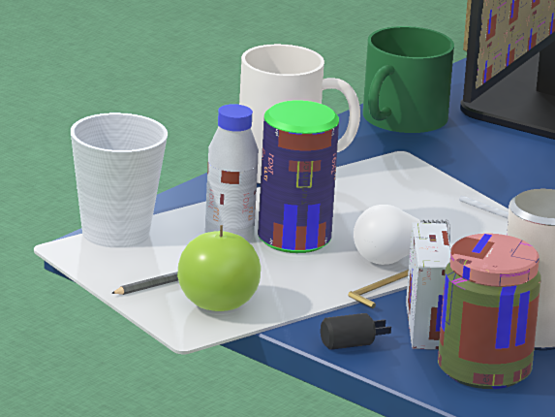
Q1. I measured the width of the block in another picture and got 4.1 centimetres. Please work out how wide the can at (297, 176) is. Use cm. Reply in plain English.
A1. It's about 6 centimeters across.

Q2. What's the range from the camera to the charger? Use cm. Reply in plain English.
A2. About 235 centimeters.

